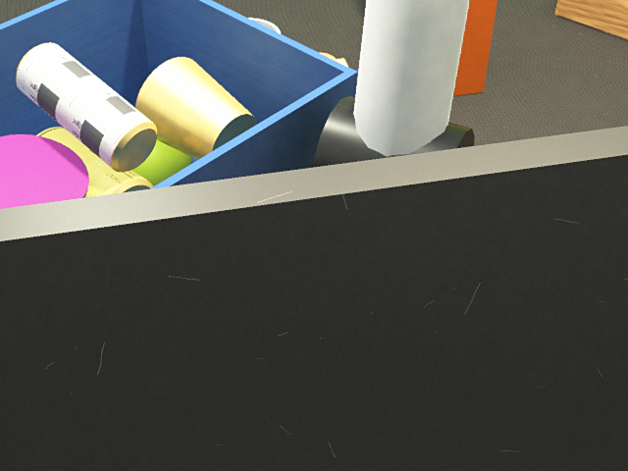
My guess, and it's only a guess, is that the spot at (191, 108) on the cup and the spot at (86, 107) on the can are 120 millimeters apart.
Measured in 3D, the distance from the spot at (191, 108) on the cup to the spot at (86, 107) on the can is 95 millimeters.
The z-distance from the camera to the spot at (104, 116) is 836 millimeters.
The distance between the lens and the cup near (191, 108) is 883 millimeters.
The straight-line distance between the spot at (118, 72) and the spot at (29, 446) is 663 millimeters.
